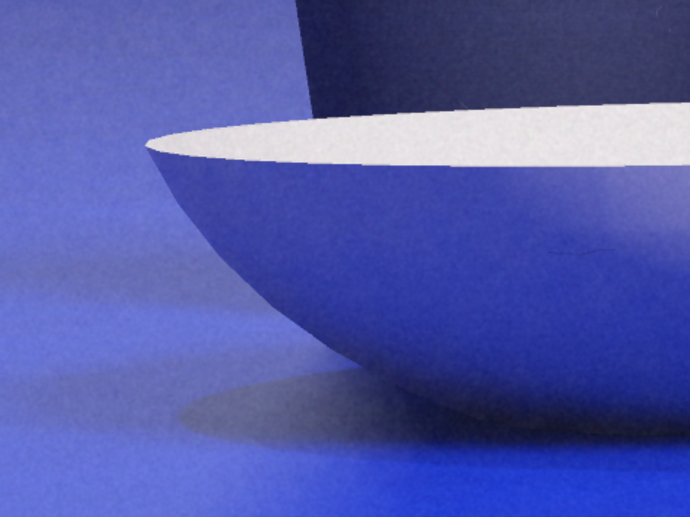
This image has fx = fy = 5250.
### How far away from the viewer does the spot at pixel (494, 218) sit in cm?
64.4 cm

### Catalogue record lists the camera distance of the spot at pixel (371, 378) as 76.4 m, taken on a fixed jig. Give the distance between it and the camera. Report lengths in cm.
That 76.4 m doesn't fit this picture. I'd estimate 76.4 cm.

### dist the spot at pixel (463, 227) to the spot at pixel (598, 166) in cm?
2.2 cm

